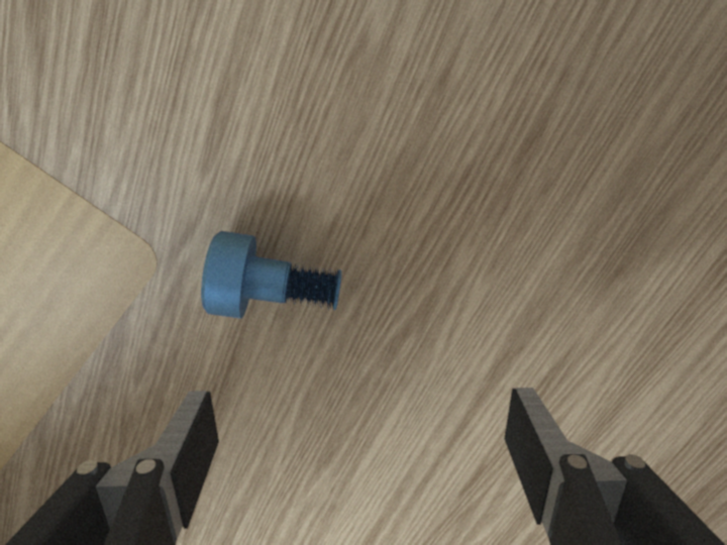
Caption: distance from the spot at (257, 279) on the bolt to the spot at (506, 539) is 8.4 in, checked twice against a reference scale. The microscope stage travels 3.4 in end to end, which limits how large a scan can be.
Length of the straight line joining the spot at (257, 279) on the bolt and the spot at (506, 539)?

8.4 in

